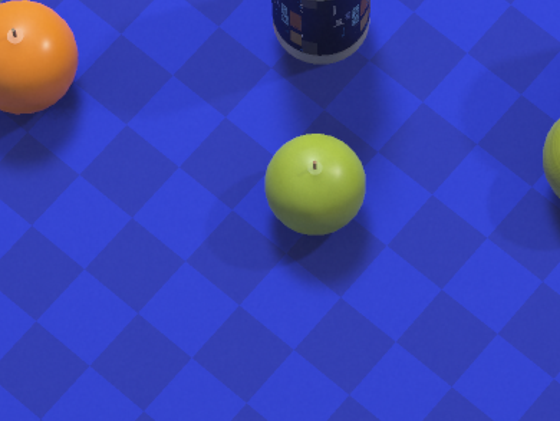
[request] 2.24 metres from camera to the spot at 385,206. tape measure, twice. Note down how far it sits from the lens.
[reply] 2.24 metres.
